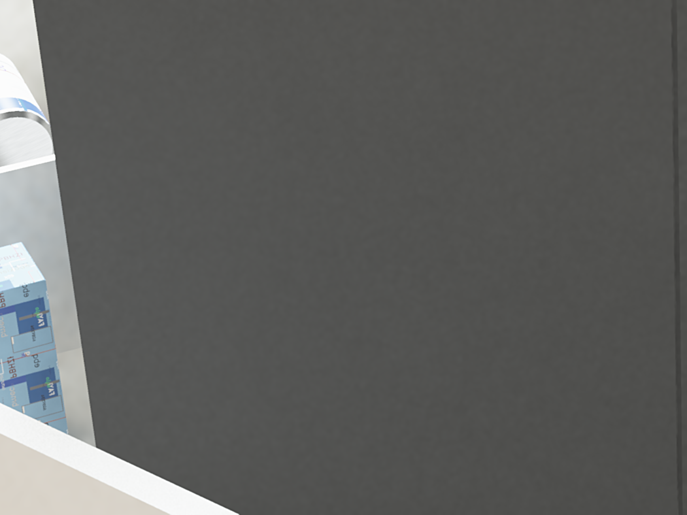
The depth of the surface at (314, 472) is 6.3 ft.
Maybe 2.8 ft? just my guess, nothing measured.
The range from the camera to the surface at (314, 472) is 6.3 ft.
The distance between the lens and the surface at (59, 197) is 7.1 ft.
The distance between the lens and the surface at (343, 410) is 6.2 ft.
